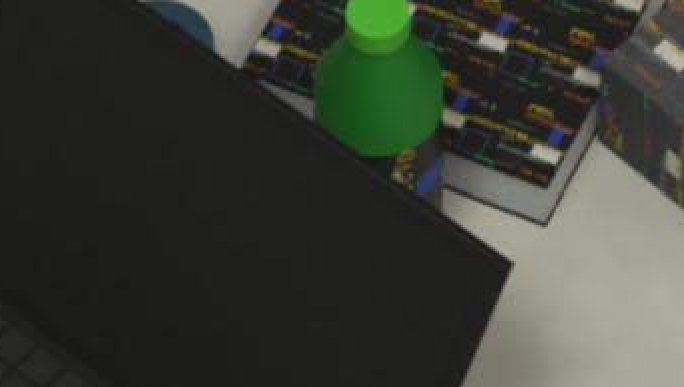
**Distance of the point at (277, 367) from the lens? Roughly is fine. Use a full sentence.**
The range from the camera to the point at (277, 367) is 2.6 m.

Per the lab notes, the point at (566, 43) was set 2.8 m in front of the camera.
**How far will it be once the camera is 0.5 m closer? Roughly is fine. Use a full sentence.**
Going by the figure you gave, it's 2.3 m.

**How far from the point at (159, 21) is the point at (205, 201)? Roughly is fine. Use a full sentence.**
Taking depth into account, the point at (205, 201) and the point at (159, 21) are 0.1 m apart.

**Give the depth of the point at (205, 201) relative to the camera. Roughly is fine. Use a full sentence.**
The distance from the camera to the point at (205, 201) is 2.7 m.

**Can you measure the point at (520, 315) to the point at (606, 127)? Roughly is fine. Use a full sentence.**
Going straight from the point at (520, 315) to the point at (606, 127) covers 0.1 m.

